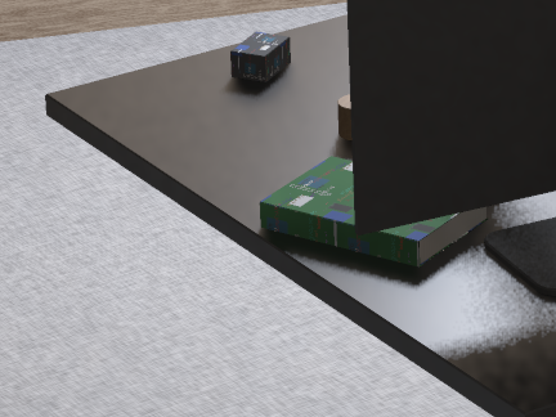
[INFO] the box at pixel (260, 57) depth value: 17 feet
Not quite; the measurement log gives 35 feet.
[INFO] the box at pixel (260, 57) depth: 35 feet
